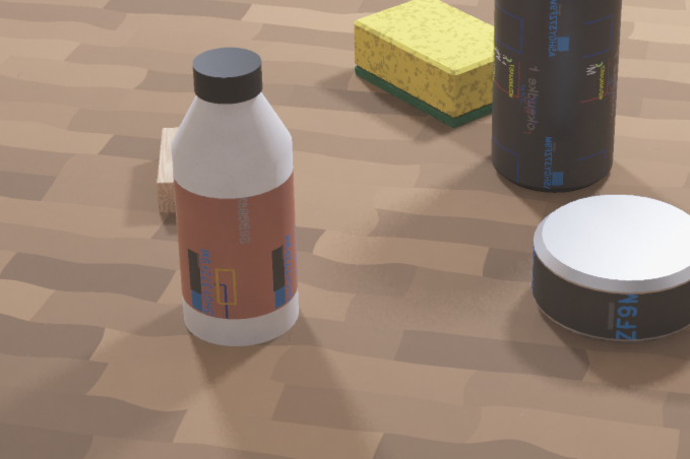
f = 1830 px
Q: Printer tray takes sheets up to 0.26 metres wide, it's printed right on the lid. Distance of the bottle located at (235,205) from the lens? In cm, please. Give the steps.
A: Real size ≈ 13.9 cm
Endpoints: (226, 47), (241, 346)
Size in the image = sqrt((241 - 226)^2 + (346 - 47)^2) = 299 px
Depth = focal length * real size / size in the image = 1830 * 13.9 / 299 = 85.1 cm
